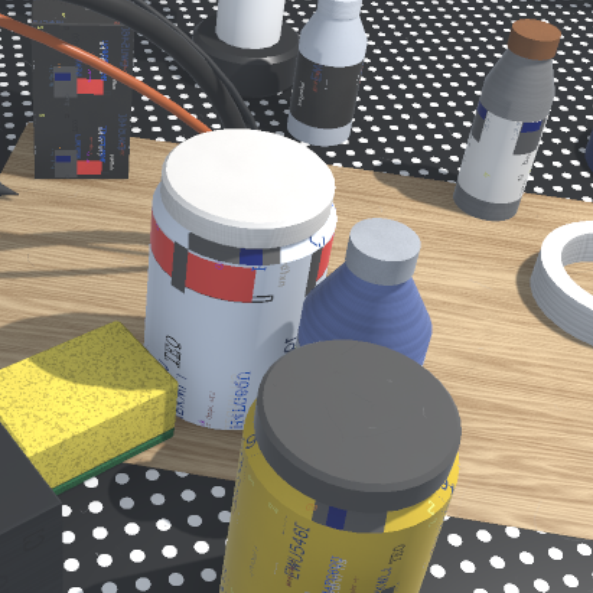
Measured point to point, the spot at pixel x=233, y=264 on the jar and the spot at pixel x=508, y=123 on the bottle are 28.1 centimeters apart.
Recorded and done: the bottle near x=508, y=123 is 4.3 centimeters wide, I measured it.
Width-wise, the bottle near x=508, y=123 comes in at 4.3 centimeters.
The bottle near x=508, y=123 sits 66.1 centimeters from the camera.
